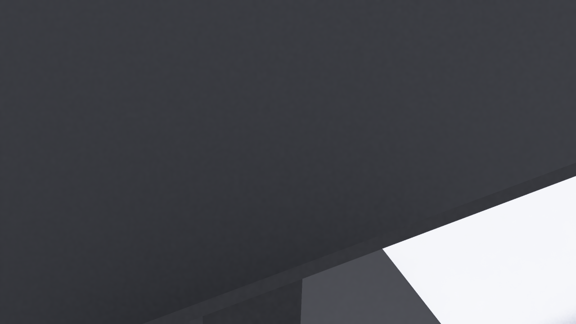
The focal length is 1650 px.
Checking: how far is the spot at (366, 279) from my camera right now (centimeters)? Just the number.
91

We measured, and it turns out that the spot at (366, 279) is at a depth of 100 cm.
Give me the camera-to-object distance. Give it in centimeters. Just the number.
100

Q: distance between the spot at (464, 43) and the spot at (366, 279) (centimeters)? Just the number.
22

